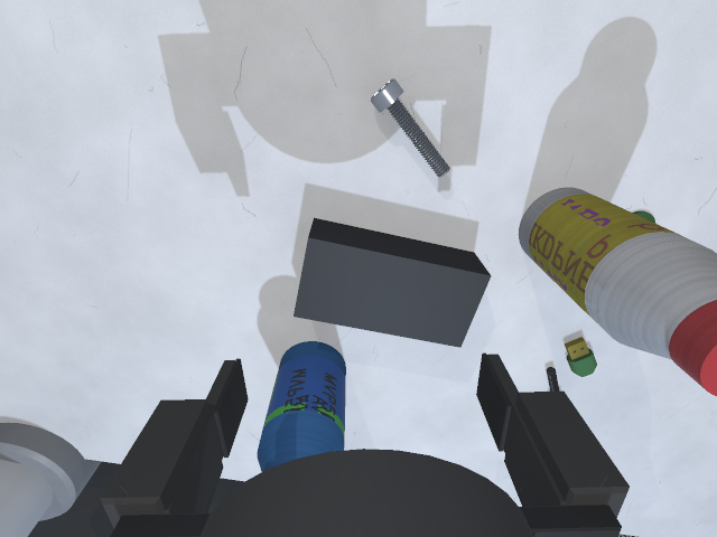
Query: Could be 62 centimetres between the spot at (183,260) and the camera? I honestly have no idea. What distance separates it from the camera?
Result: It's 23.2 centimetres away.
